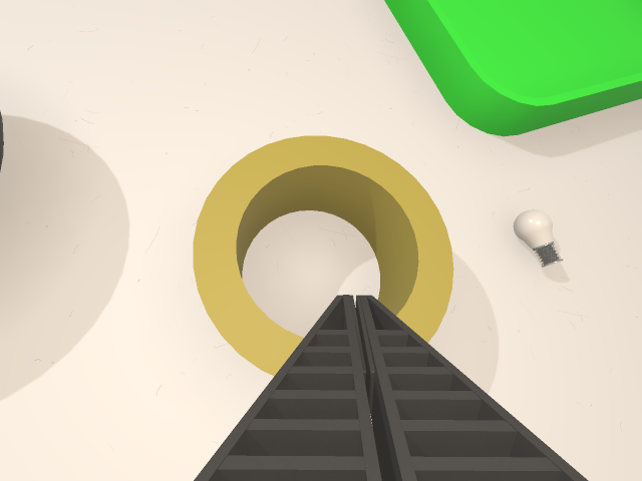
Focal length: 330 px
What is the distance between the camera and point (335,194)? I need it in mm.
It's 173 mm away.
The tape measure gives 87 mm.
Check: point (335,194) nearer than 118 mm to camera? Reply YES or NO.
YES
